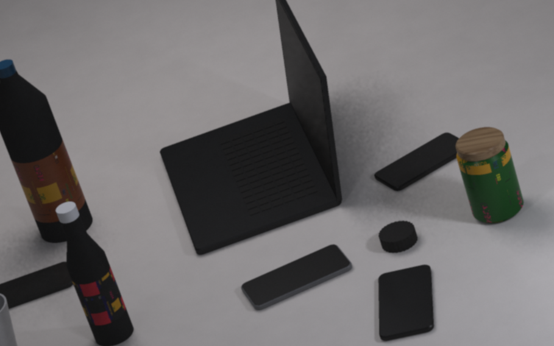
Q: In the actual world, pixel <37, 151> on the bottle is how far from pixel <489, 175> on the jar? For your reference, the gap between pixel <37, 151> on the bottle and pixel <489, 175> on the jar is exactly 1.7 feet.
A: 1.7 feet
